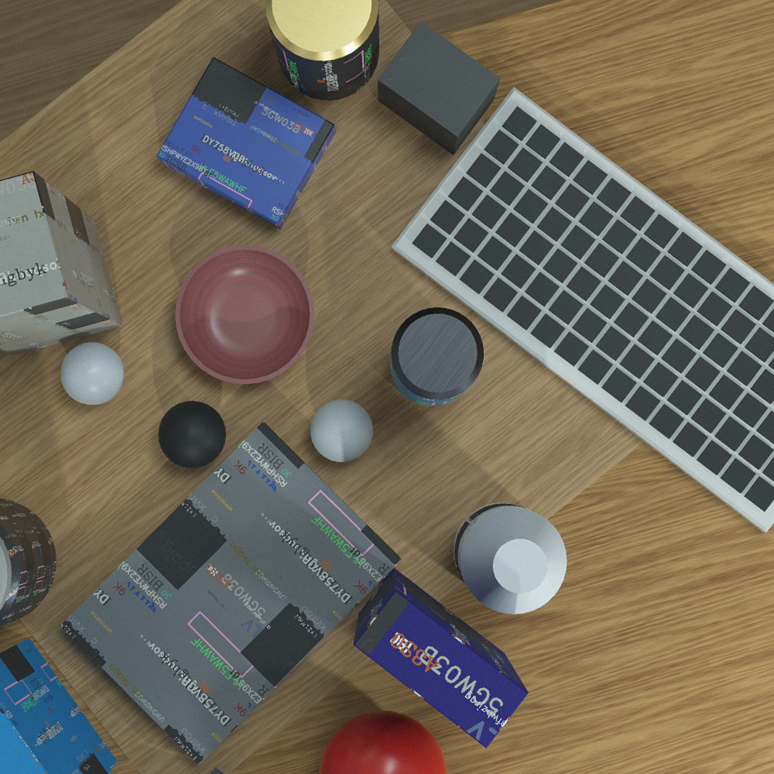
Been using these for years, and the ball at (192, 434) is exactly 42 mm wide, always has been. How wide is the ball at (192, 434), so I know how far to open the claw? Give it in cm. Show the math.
Physical span = 4.2 cm, as given
No estimate is needed, so the answer is 4.2 cm.
